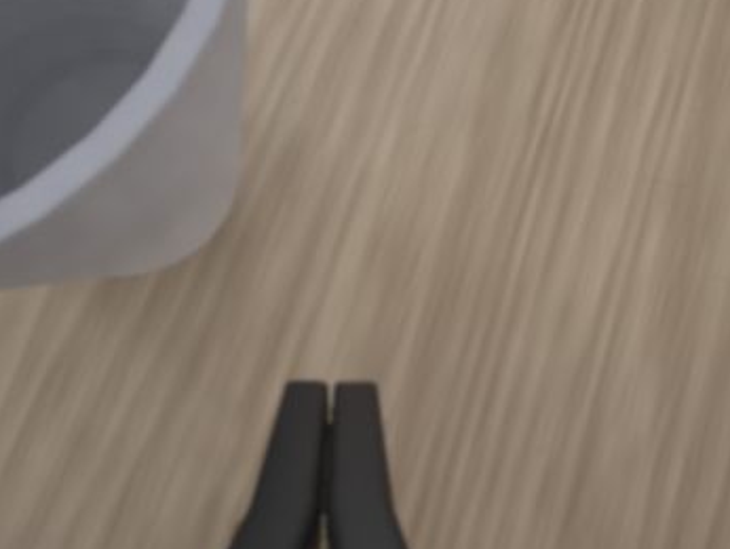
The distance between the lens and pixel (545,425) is 6.4 in.
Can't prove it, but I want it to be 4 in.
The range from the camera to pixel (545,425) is 6.4 in.
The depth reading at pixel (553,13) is 6.8 in.
